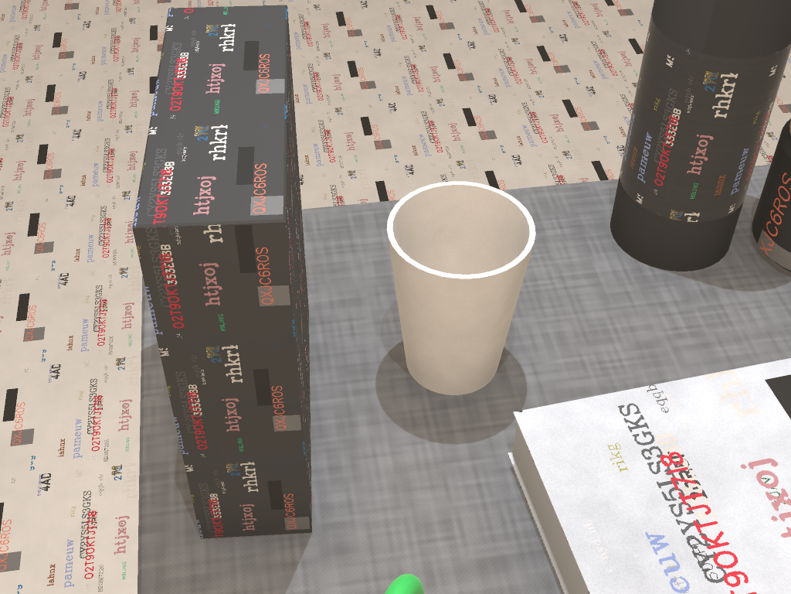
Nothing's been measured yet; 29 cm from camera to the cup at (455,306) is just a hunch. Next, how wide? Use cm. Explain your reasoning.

Distance from the camera ≈ 52.8 cm
Opposite edges: (392, 268), (515, 304)
Span in pixels = √((515 − 392)² + (304 − 268)²) = 128 px
Focal length ≈ 1050 px
Physical span = distance from the camera × span in pixels / focal length = 52.8 × 128 / 1050 = 6.4 cm
